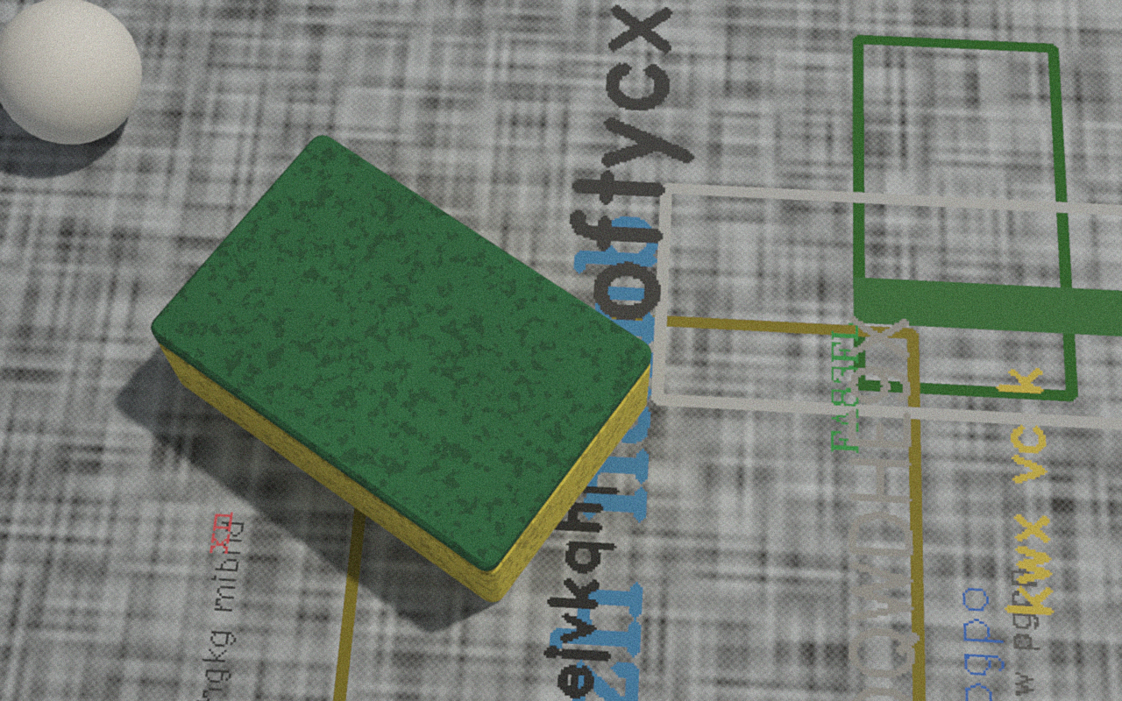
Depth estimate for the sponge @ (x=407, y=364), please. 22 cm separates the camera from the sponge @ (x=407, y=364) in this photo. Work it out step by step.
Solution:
Distance from the camera = 22.0 cm (your figure)
So the depth is 22.0 cm.
